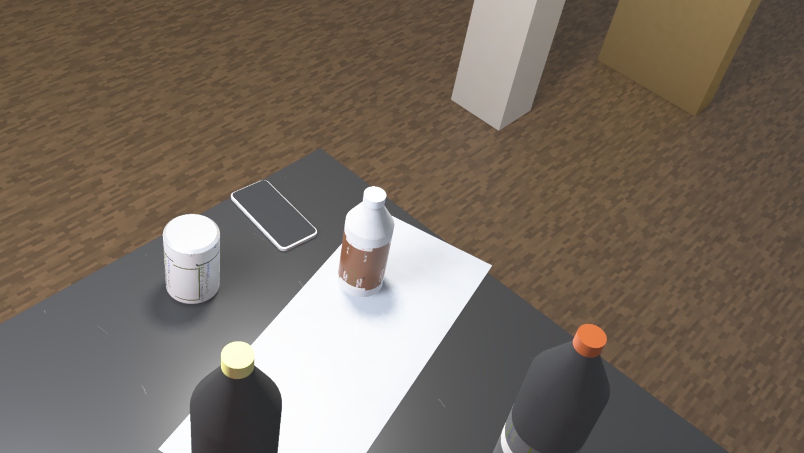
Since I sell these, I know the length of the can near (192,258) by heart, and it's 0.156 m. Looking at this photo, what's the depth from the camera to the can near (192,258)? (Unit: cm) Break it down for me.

Actual size = 15.6 cm (as stated)
Edges: (191, 214), (191, 303)
Size in the image = 303 - 214 = 89 px
Focal length ≈ 870 px
Distance from the camera = focal length * actual size / size in the image = 870 * 15.6 / 89 = 152.5 cm
